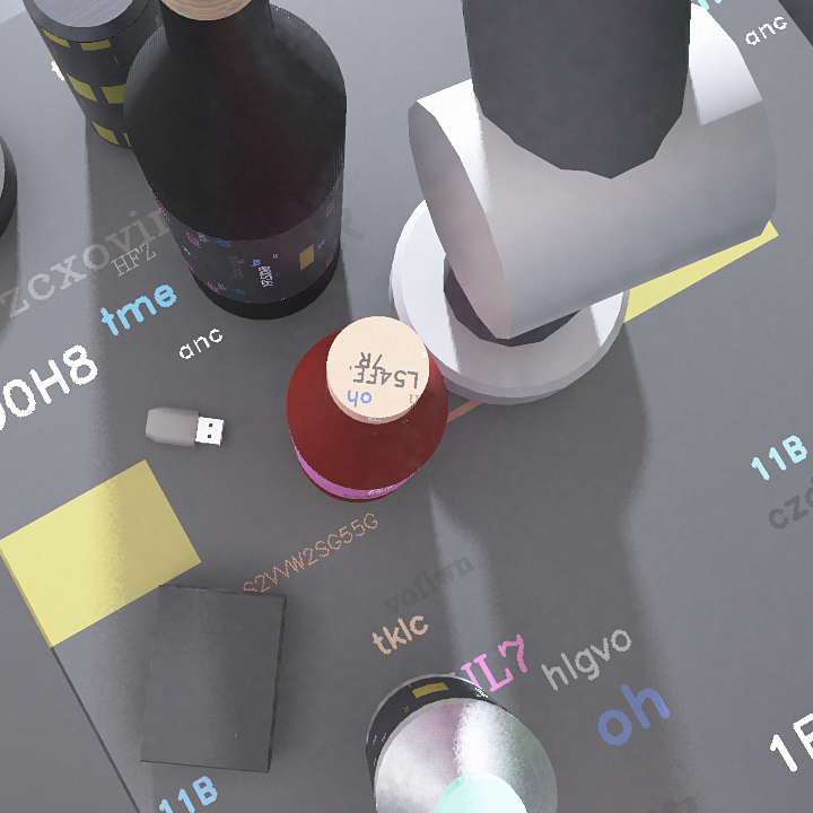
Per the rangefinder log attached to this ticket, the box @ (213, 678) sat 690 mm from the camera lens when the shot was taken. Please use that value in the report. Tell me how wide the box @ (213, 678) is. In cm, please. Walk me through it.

Distance ~ 69.0 cm, as given
Edges: (149, 671), (278, 684)
Size in the image = sqrt((278 - 149)**2 + (684 - 671)**2) = 130 px
Focal length ~ 1210 px
Physical size = distance * size in the image / focal length = 69.0 * 130 / 1210 = 7.4 cm
